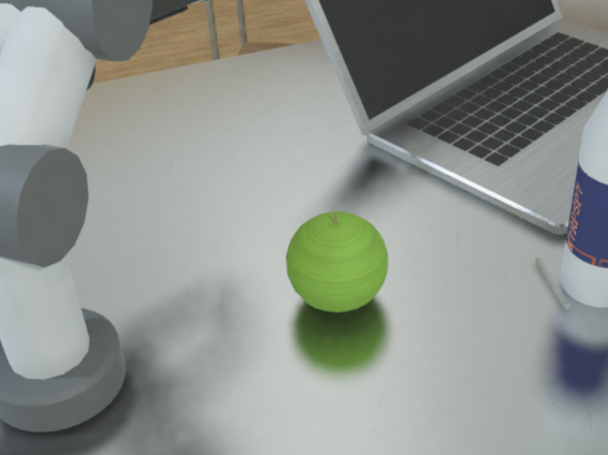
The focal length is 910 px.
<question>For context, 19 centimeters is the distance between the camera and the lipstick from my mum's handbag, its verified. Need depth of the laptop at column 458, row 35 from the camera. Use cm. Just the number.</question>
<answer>96.7</answer>
